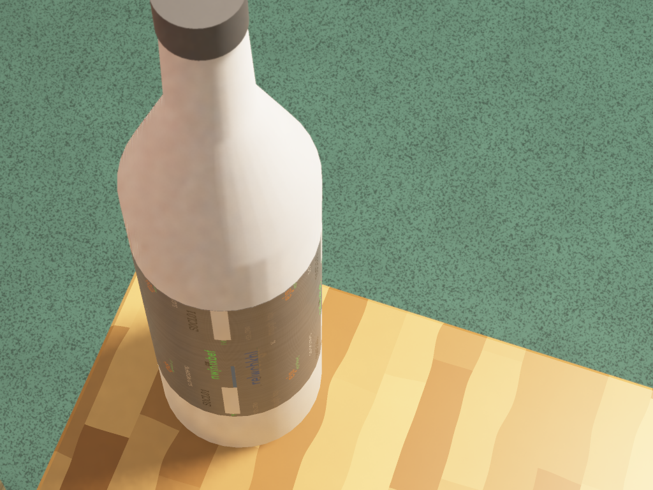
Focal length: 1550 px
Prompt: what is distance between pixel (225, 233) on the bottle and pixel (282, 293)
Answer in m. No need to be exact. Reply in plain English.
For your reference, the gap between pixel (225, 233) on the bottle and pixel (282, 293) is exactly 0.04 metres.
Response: 0.04 metres

